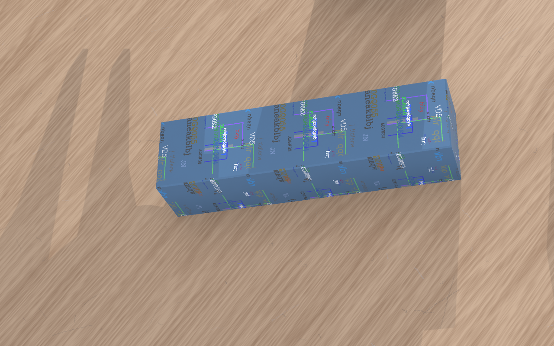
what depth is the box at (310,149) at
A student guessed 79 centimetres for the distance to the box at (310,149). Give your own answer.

Approximately 65 centimetres.

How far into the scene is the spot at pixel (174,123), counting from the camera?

That's 69 centimetres.

